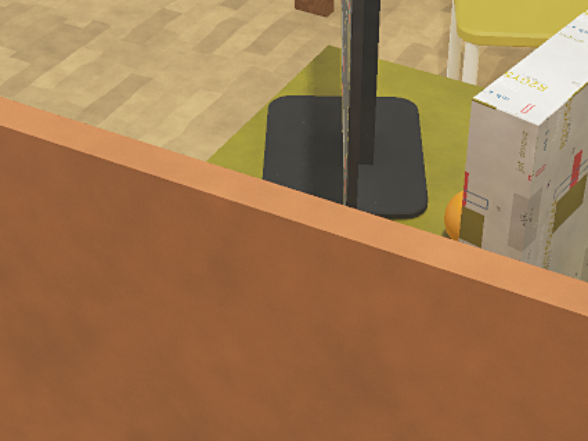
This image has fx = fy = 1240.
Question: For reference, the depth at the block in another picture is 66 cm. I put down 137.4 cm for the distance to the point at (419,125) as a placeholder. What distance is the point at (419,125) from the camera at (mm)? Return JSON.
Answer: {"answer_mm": 1370}

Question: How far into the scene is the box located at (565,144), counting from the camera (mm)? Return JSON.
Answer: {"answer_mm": 916}

